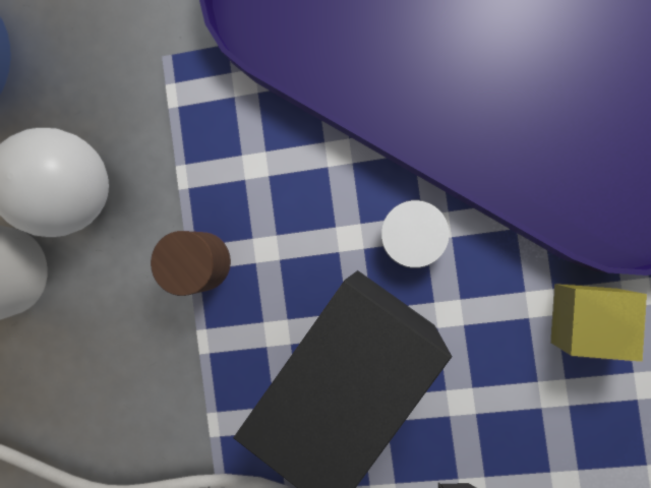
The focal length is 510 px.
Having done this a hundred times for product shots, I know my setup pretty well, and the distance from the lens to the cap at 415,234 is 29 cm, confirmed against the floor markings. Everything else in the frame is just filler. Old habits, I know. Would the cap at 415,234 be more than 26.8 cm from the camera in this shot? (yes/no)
Yes
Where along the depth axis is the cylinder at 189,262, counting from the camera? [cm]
The distance between the lens and the cylinder at 189,262 is 29 cm.
